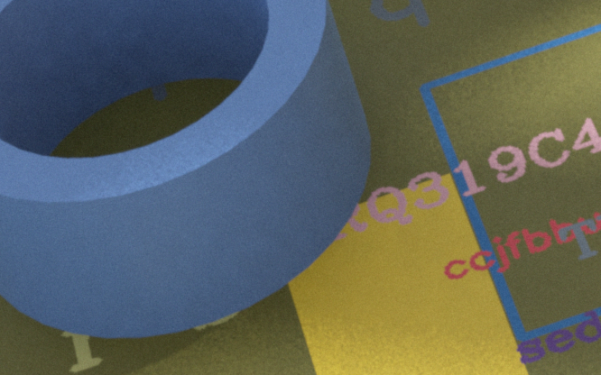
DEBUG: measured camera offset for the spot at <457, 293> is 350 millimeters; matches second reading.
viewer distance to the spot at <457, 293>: 350 millimeters
